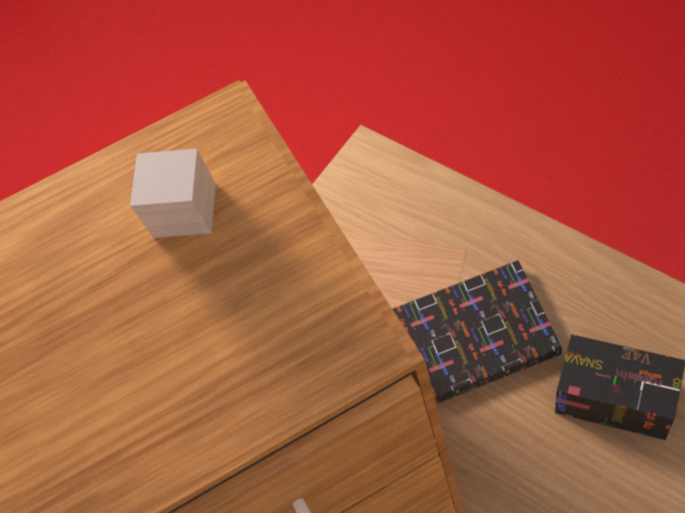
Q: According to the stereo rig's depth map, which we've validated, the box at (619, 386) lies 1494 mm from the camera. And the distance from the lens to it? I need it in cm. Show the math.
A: Depth ≈ 149.4 cm (your figure)
Answer: 149.4 cm
